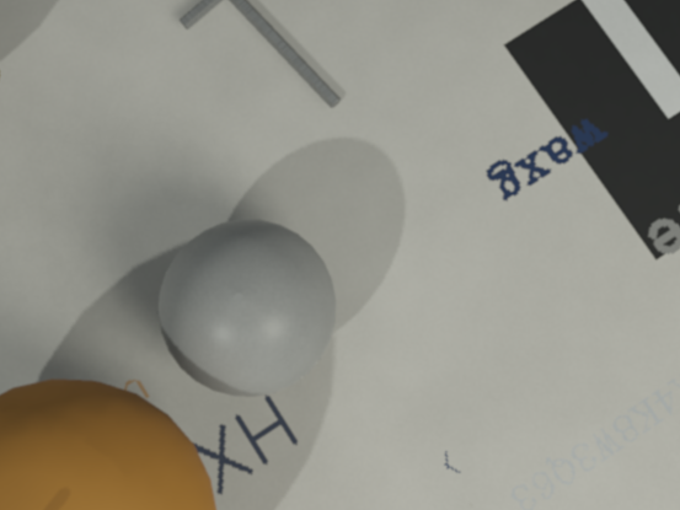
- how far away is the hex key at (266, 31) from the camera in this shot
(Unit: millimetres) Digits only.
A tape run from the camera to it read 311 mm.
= 311
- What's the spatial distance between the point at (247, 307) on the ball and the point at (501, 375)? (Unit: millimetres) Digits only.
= 76
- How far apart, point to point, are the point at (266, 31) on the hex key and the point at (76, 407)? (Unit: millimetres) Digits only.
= 117
